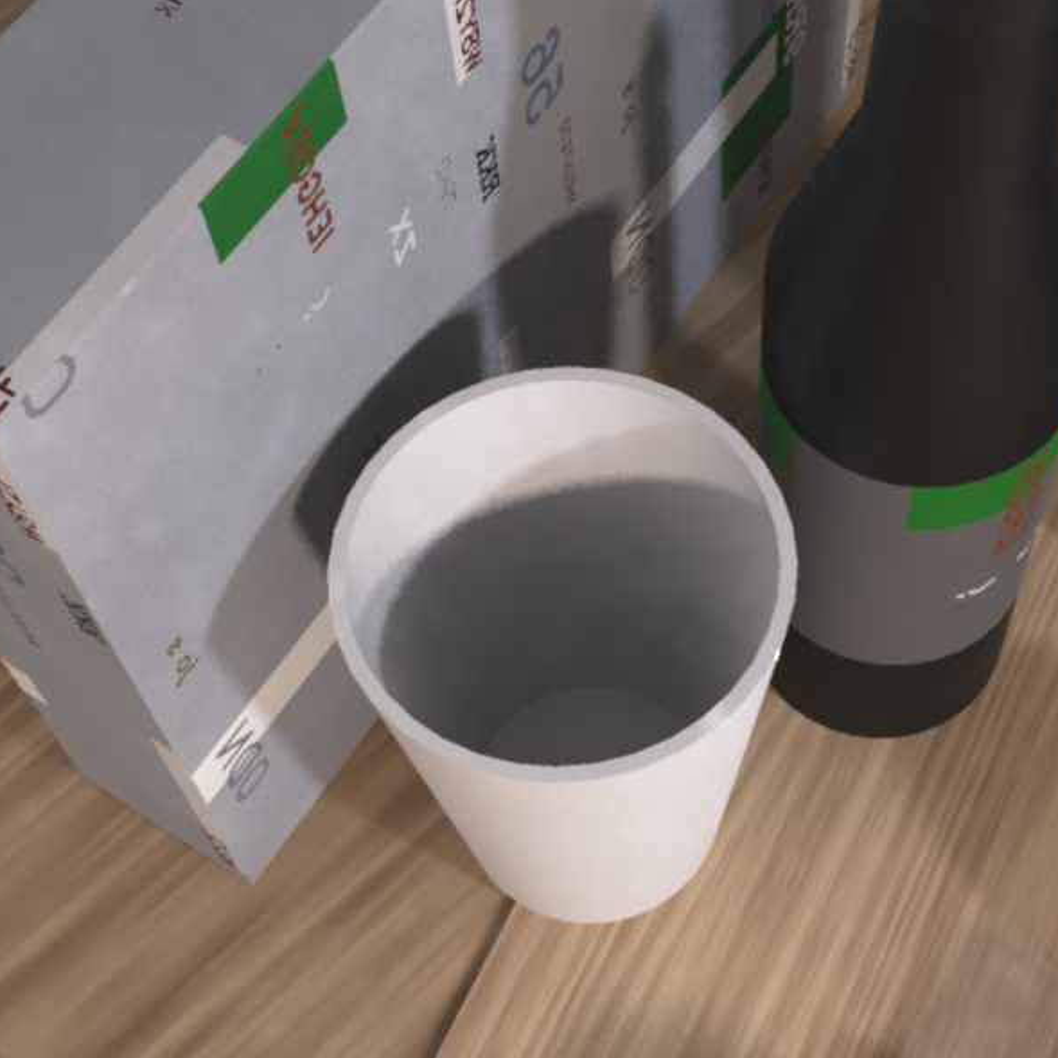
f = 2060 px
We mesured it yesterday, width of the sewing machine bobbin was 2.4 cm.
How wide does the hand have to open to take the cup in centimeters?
8.1 cm.
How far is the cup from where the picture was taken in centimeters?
45.7 cm.
